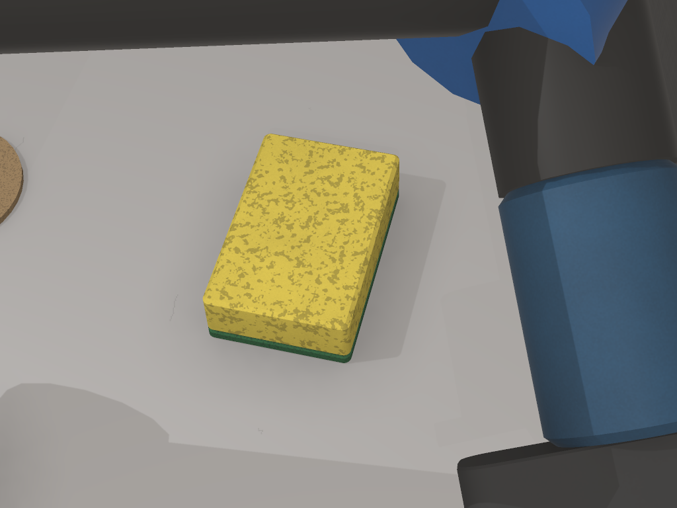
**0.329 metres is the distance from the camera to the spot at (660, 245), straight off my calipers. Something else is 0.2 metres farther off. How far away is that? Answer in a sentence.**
Going by the figure you gave, it's 0.529 metres.

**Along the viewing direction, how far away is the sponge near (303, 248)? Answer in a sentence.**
That's 0.615 metres.

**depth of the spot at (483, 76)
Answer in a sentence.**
The camera is 0.348 metres from the spot at (483, 76).

